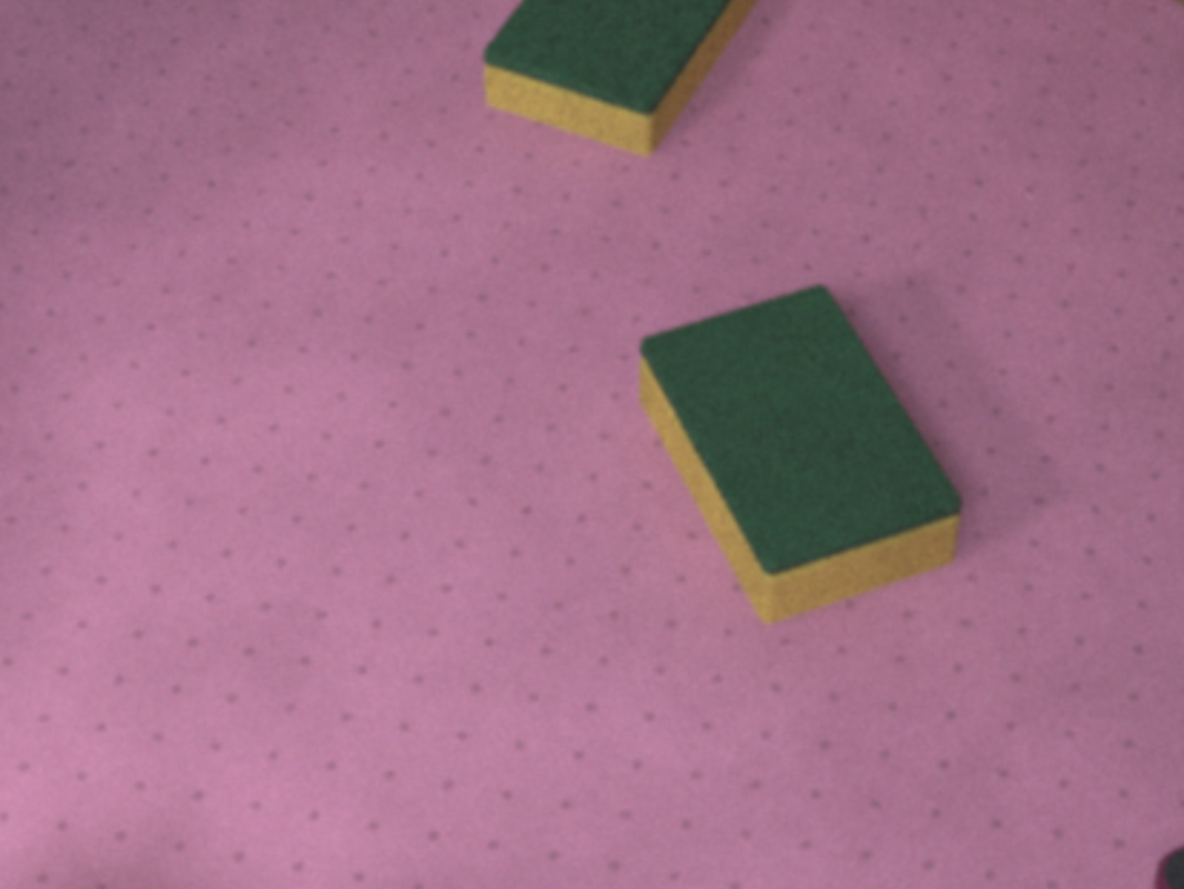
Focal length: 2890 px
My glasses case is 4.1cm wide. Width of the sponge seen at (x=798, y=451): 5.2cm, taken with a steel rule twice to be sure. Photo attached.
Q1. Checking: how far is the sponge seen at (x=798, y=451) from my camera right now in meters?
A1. 0.653

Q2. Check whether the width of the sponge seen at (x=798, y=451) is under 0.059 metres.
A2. yes

